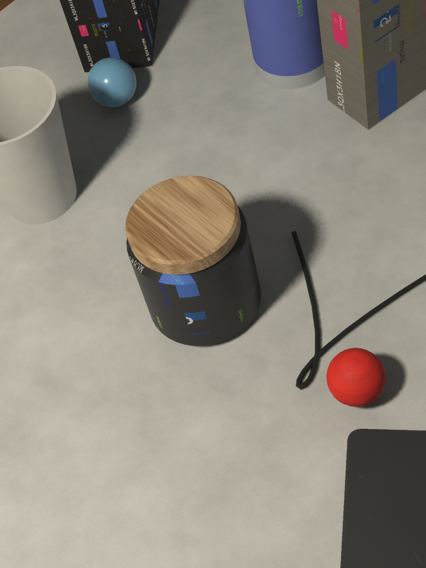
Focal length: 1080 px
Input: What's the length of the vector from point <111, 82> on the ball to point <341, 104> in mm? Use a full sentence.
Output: The Euclidean distance from point <111, 82> on the ball to point <341, 104> measures 196mm.
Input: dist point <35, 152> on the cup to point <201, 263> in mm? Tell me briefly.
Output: From point <35, 152> on the cup to point <201, 263> it is 185mm.
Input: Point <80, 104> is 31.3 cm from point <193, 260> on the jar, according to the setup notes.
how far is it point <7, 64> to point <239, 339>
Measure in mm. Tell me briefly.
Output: A string stretched from point <7, 64> to point <239, 339> would measure 398mm.
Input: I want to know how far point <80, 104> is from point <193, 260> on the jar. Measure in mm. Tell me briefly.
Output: Straight-line distance, point <193, 260> on the jar to point <80, 104>: 313mm.
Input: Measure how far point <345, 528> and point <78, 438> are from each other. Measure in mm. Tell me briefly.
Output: As the crow flies, point <345, 528> to point <78, 438> is 202mm.
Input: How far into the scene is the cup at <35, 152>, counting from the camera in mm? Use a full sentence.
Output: The distance between the lens and the cup at <35, 152> is 818mm.
